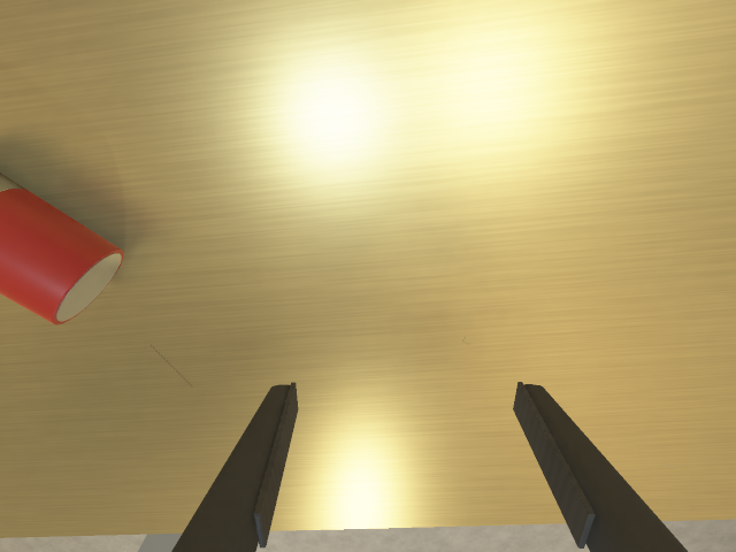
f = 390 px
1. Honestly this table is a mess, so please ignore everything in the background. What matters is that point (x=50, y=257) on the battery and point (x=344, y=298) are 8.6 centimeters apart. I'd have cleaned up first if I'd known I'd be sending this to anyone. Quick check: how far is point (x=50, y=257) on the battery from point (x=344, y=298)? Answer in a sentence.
The stated value is 8.6 centimeters.
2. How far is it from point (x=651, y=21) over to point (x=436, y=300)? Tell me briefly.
Straight line: 9.6 centimeters.
